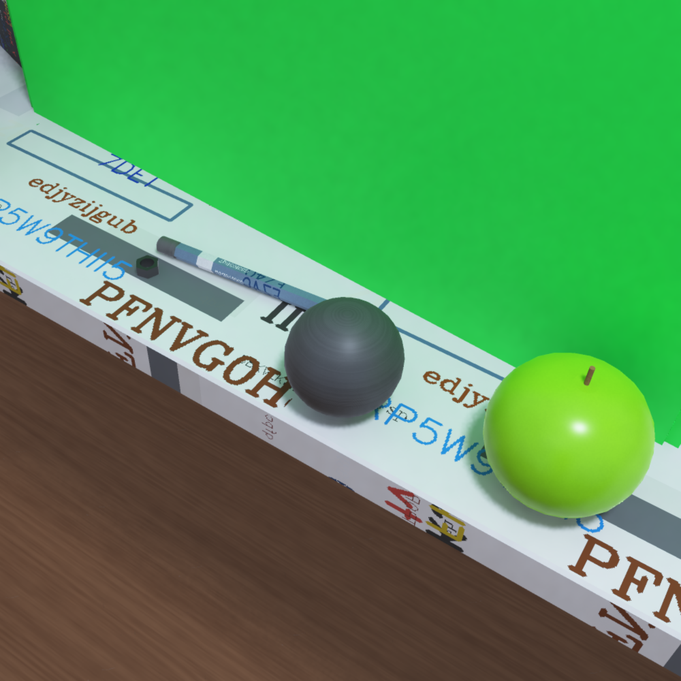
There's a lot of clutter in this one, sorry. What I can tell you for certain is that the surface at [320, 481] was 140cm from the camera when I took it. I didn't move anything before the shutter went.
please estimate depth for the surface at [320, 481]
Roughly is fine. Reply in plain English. Seen from the camera, the surface at [320, 481] lies at a depth of 140cm.
